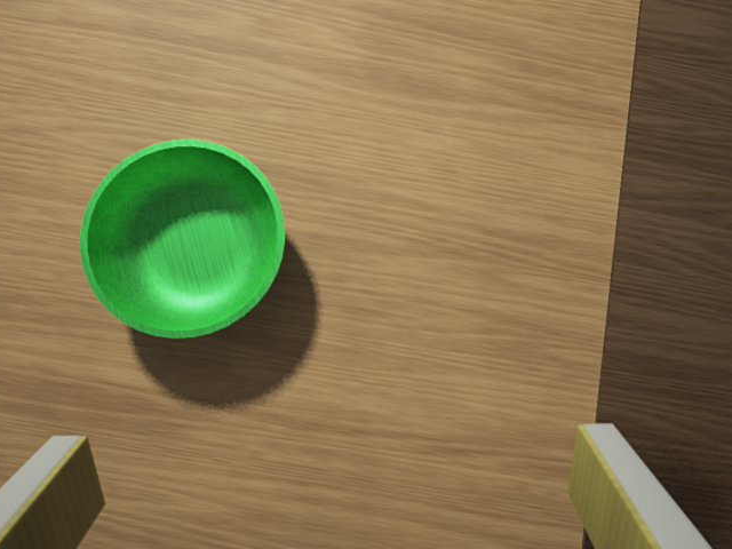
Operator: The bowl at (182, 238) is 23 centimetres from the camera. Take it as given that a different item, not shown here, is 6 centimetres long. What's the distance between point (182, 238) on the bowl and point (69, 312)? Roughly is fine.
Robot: 6 centimetres
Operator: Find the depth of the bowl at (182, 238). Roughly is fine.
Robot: 23 centimetres
